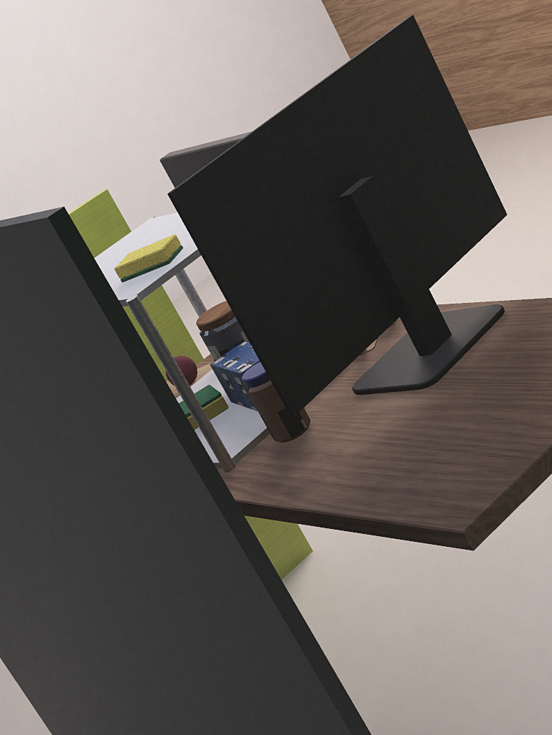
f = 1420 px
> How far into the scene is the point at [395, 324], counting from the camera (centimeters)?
230
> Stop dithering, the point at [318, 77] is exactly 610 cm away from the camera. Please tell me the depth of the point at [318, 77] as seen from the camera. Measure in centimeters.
610
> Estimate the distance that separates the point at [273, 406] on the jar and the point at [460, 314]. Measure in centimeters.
34
